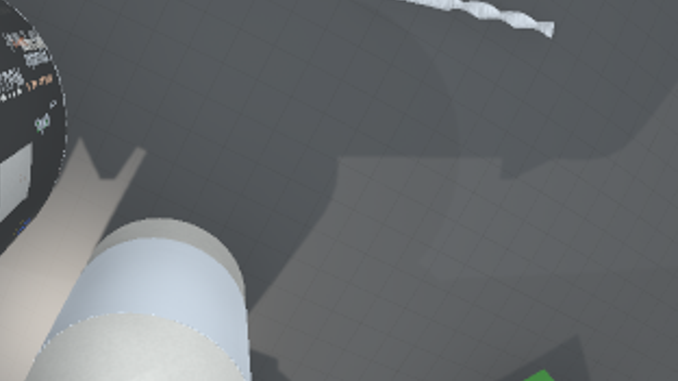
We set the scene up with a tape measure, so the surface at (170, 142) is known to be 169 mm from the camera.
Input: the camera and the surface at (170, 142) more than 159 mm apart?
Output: yes
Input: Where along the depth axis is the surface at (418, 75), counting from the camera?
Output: approximately 176 mm
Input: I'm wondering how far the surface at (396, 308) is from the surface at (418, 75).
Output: approximately 72 mm
